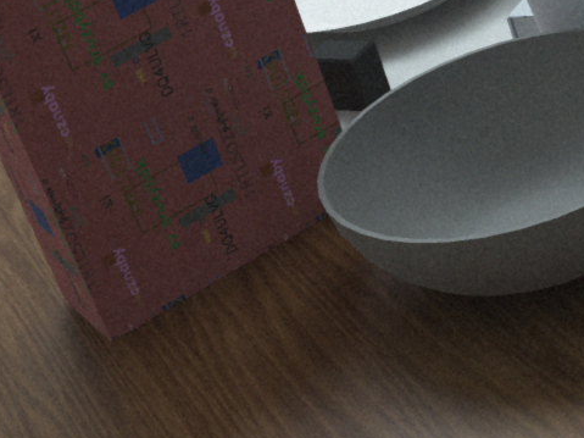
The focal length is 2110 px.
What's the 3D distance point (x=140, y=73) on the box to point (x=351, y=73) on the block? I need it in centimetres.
around 18.5 cm
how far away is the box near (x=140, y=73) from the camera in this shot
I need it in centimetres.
around 102.9 cm
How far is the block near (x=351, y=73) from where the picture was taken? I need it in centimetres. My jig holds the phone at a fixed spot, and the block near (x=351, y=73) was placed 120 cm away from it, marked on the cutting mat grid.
120 cm
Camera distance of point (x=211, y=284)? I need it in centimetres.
around 110.2 cm
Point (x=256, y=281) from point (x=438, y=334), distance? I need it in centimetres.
around 13.5 cm
